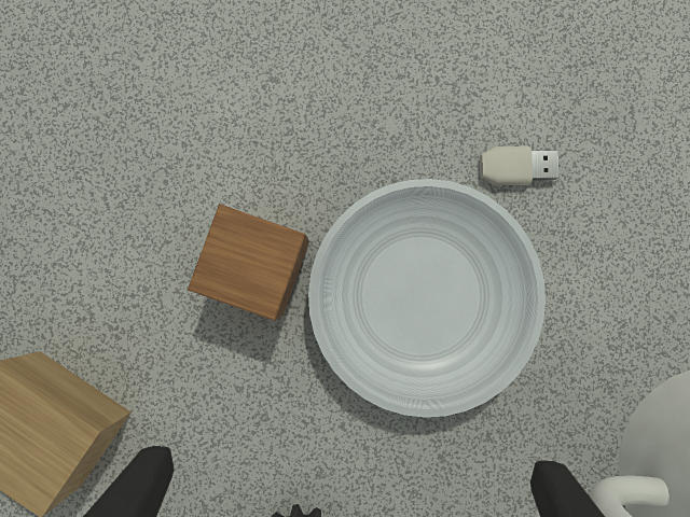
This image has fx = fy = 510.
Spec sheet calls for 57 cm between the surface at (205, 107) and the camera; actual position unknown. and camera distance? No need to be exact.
Approximately 22 cm.
